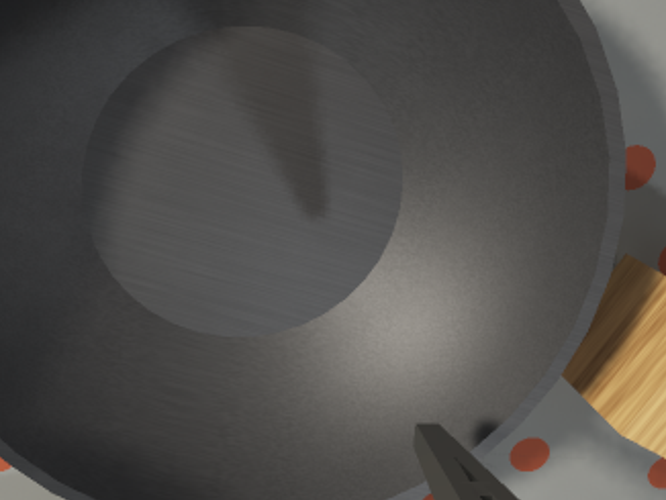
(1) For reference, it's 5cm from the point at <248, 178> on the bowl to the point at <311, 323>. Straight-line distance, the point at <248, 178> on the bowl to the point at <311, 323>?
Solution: 5cm.
